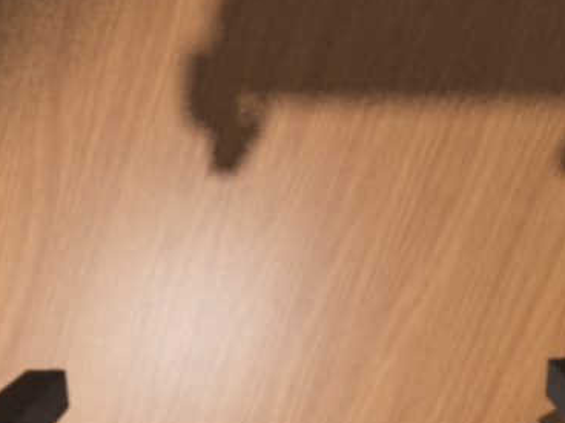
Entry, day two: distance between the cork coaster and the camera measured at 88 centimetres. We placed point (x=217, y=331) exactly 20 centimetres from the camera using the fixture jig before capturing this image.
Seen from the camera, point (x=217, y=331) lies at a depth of 20 centimetres.
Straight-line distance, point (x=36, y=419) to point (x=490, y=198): 16.6 centimetres.
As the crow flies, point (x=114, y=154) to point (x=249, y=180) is 5.5 centimetres.
